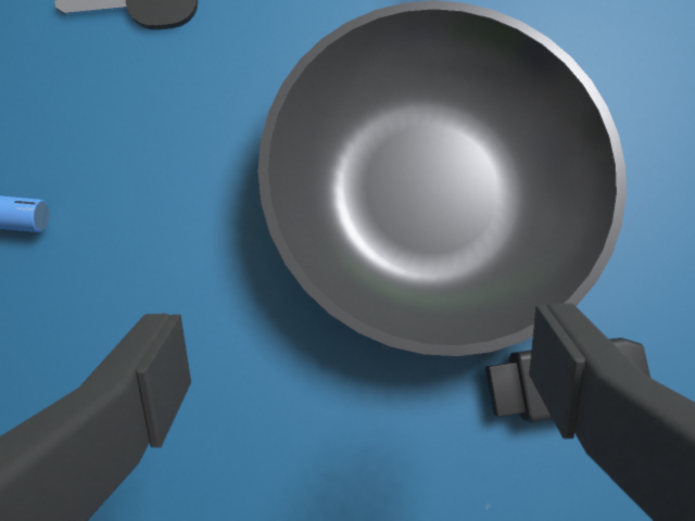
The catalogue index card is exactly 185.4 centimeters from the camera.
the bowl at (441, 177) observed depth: 19 centimeters.
